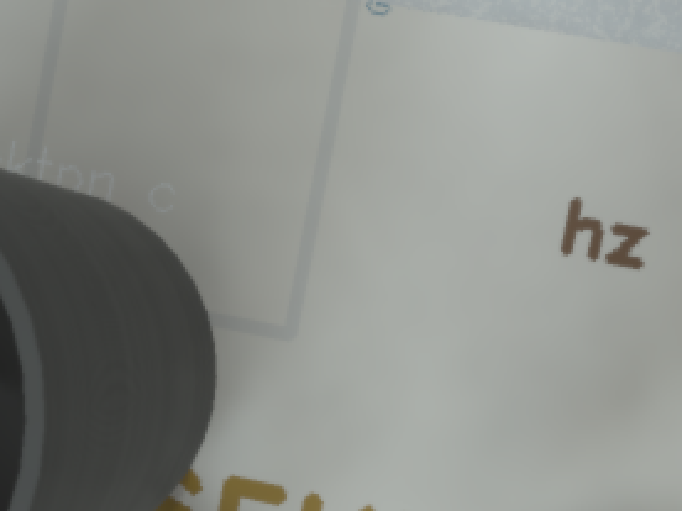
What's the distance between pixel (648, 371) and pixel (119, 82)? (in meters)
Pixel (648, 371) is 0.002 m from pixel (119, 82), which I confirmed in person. It looks closer to 0.147 m, so I'd double-check that 0.002 m.
